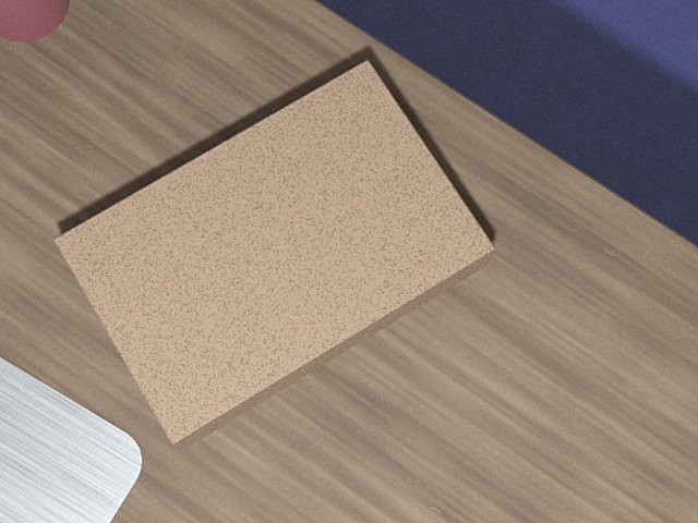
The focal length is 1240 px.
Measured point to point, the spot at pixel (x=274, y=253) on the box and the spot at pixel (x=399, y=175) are 70 mm apart.
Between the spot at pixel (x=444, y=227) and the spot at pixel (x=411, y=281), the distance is 31 mm.
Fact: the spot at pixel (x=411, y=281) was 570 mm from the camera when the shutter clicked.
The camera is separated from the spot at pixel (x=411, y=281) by 570 mm.
